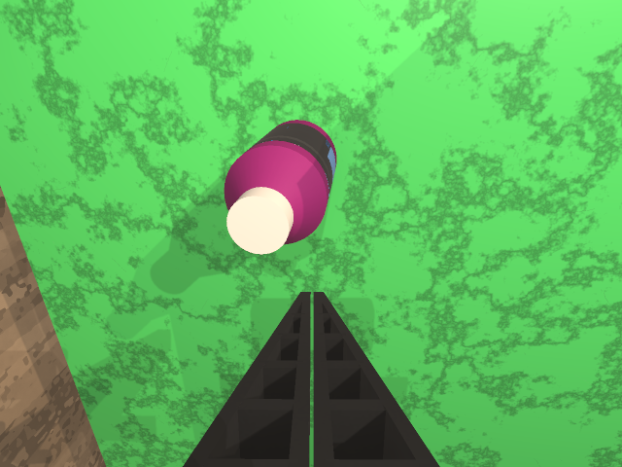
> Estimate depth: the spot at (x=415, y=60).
9.8 inches
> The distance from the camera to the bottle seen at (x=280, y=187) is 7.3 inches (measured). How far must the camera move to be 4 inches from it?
3.3 inches
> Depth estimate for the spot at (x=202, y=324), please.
14.7 inches
